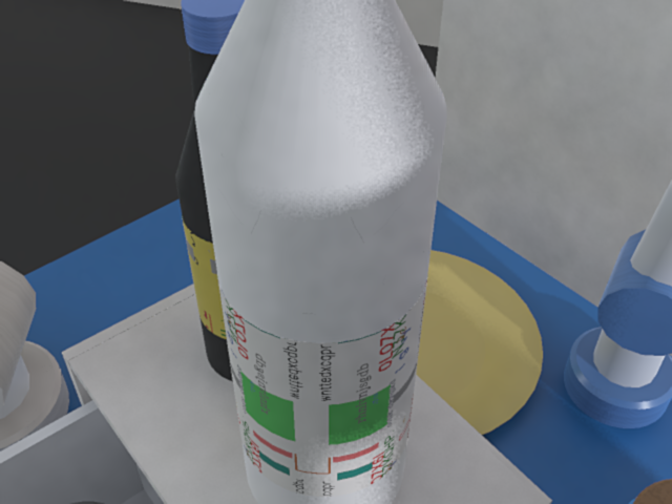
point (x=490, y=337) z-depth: 0.706 m
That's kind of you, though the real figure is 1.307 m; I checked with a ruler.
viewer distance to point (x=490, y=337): 1.307 m
